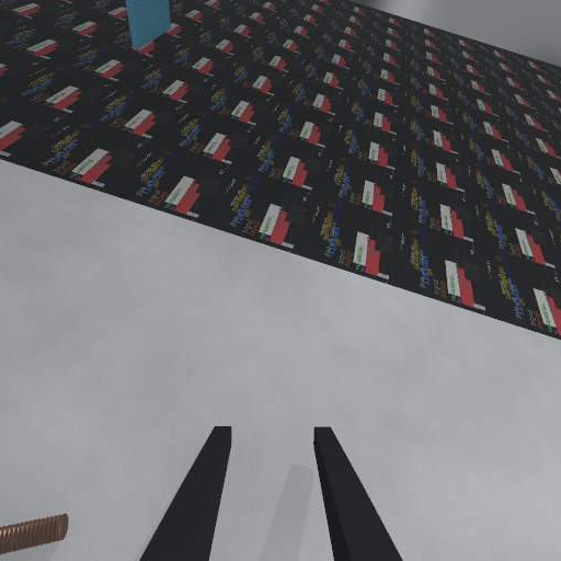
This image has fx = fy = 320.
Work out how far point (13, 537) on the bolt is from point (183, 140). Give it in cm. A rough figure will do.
153 centimeters
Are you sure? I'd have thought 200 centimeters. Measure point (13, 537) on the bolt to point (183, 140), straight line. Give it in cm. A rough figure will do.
153 centimeters
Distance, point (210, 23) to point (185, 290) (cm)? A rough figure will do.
284 centimeters
